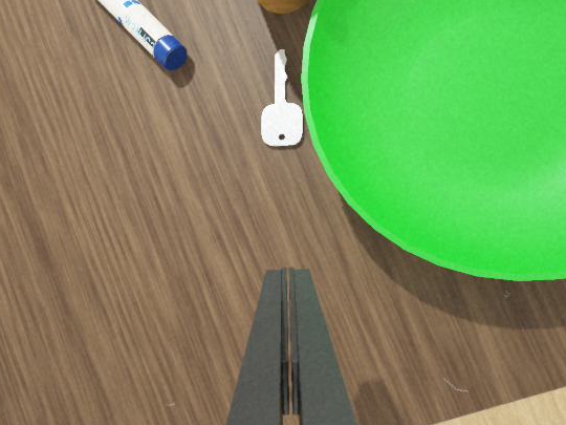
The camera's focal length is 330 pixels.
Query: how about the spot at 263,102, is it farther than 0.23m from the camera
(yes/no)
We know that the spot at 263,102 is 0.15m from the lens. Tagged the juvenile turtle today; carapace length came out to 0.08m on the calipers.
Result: no
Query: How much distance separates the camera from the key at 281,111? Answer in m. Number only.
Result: 0.15
